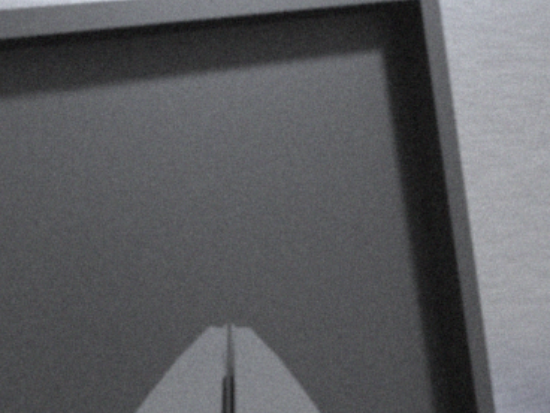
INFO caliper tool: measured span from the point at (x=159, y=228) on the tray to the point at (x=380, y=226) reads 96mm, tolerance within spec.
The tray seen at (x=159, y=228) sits 216mm from the camera.
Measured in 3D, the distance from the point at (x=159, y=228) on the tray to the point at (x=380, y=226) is 96mm.
